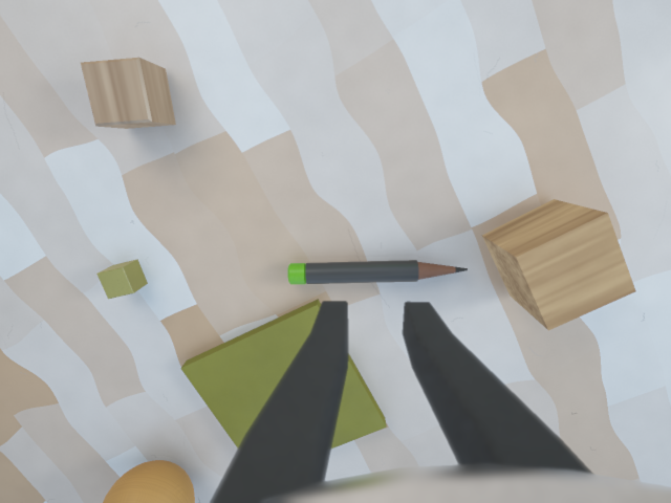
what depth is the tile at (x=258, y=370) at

22.9 centimetres

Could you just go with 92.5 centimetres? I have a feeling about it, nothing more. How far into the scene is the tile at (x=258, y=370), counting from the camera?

22.9 centimetres

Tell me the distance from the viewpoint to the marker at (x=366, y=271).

20.6 centimetres

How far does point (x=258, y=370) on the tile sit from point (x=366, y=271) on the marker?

9.5 centimetres

